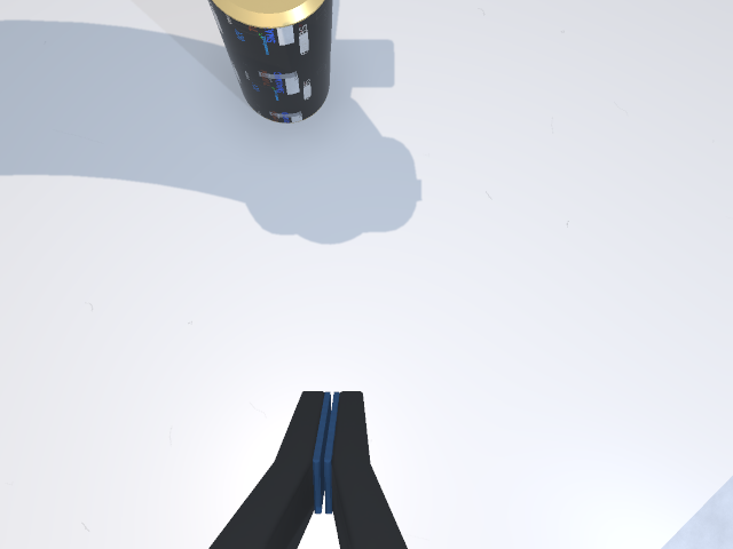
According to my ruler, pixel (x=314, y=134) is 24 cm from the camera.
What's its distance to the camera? 24 cm
